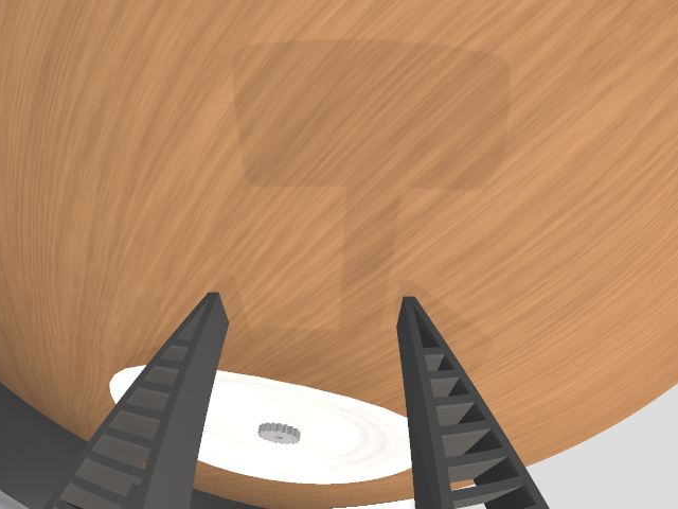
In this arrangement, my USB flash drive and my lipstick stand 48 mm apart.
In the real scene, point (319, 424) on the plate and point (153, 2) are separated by 258 mm, point to point.
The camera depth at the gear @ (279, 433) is 214 mm.
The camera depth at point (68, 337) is 182 mm.
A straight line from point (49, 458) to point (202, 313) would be 848 mm long.
